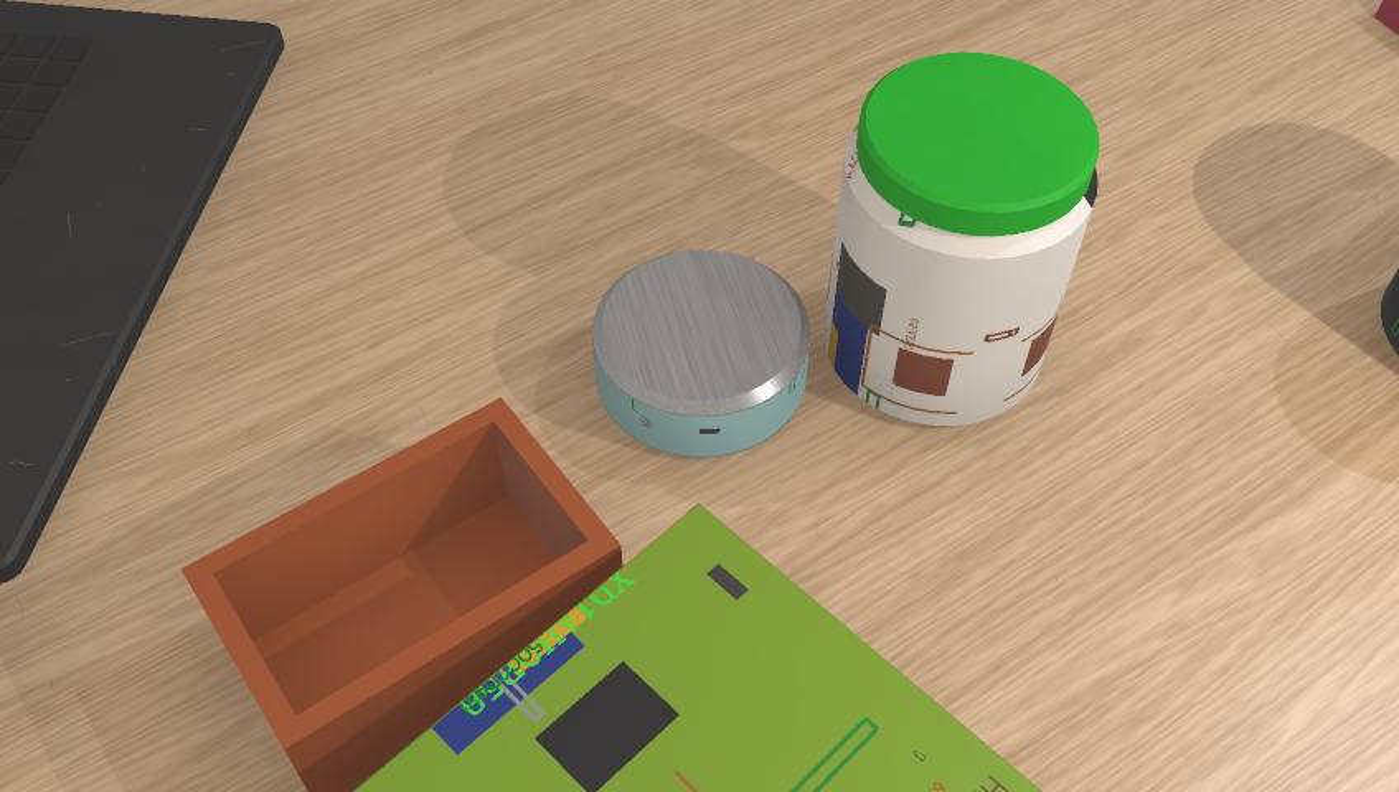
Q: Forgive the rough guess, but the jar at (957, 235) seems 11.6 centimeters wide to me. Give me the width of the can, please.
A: 8.1 centimeters
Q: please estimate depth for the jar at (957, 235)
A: 45.6 centimeters
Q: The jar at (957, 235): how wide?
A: 8.5 centimeters
